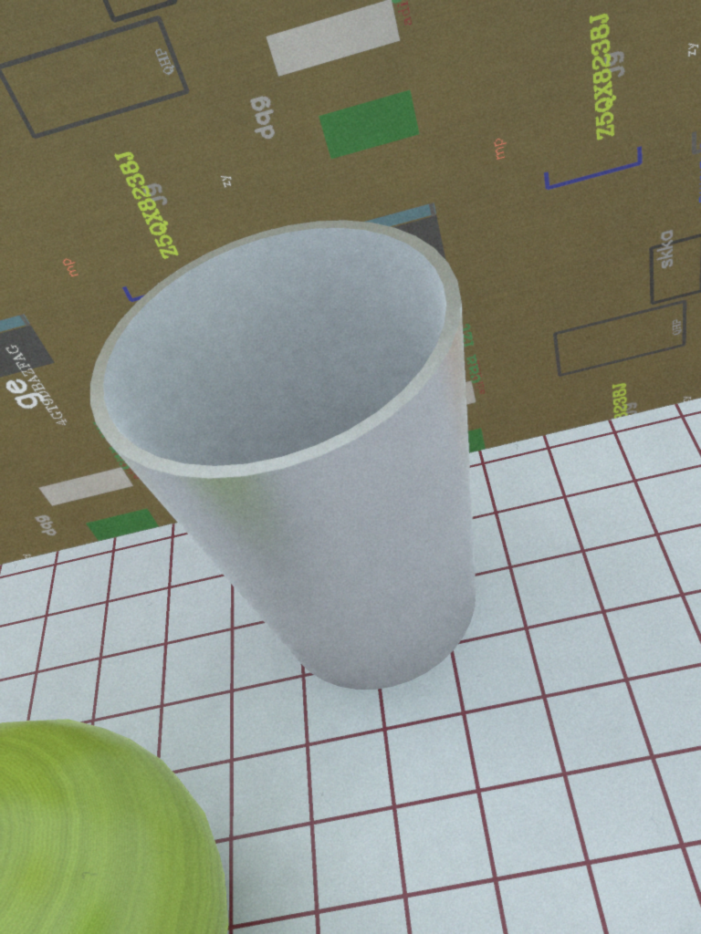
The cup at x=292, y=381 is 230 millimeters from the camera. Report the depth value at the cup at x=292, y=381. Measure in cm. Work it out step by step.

Depth ≈ 23.0 cm (as stated)
So the depth is 23.0 cm.
